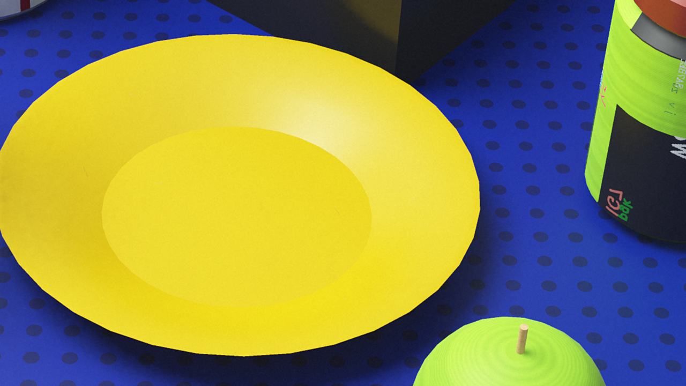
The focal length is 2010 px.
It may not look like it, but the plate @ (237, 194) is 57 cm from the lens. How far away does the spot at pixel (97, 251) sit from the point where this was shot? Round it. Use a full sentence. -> Seen from the camera, the spot at pixel (97, 251) lies at a depth of 55 cm.
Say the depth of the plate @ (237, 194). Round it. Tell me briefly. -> The depth of the plate @ (237, 194) is 57 cm.
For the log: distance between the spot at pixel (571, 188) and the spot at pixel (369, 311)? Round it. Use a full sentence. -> In the real scene, the spot at pixel (571, 188) and the spot at pixel (369, 311) are separated by 9 cm, point to point.
